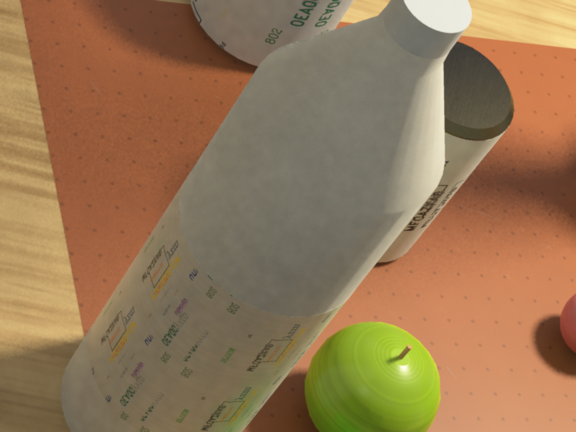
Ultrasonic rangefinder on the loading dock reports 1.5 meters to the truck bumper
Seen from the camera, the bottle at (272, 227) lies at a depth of 0.83 meters.
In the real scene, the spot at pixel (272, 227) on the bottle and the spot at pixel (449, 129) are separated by 0.227 meters, point to point.
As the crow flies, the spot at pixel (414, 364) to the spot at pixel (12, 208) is 0.219 meters.
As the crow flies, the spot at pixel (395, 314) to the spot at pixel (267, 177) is 0.308 meters.
